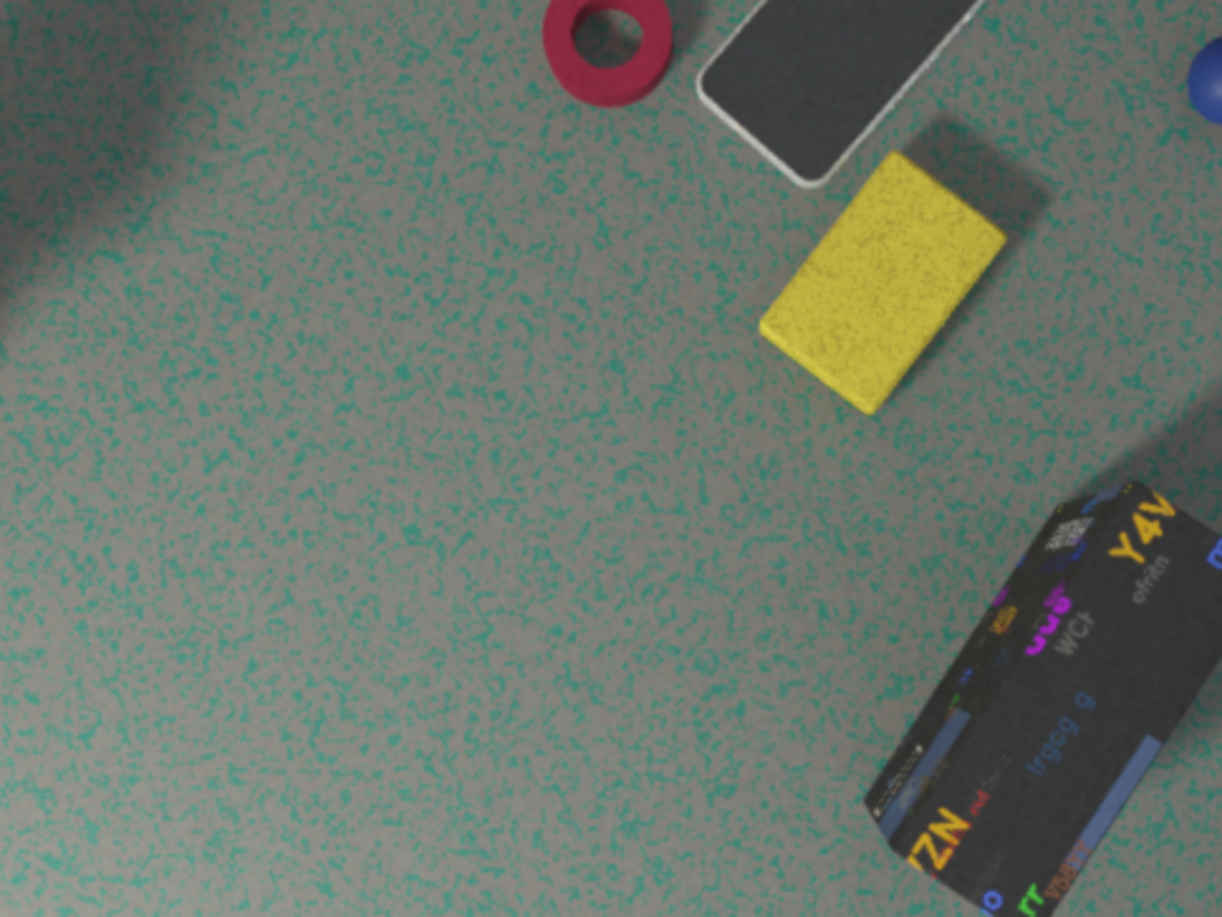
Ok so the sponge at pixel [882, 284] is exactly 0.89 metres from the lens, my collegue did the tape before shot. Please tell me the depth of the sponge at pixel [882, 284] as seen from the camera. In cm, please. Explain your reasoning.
Distance from the camera ≈ 89.0 cm (as stated)
There's nothing to calculate: the depth is 89.0 cm.
